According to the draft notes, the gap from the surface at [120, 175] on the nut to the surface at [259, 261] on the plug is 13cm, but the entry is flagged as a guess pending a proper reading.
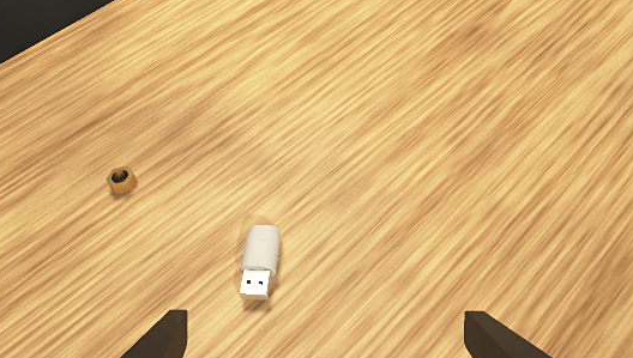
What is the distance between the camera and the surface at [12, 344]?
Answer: 25.7cm
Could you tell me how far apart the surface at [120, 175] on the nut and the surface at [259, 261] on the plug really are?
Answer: 10cm
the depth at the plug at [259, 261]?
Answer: 26.1cm
